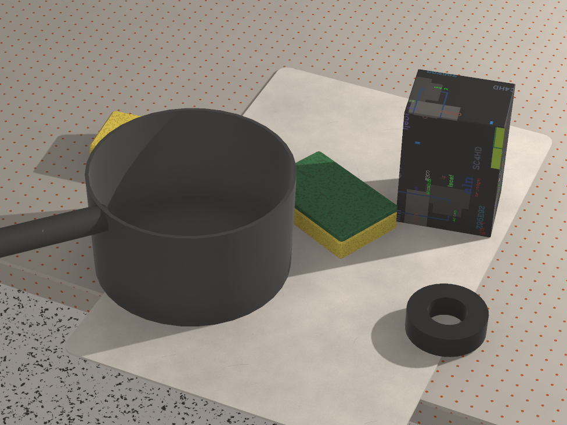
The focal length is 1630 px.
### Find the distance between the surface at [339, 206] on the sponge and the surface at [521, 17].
Roughly 0.4 metres.

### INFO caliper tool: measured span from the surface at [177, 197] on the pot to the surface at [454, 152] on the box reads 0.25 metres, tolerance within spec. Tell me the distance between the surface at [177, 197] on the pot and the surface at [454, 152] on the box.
0.25 metres.

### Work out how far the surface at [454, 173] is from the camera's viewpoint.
Roughly 1.38 metres.

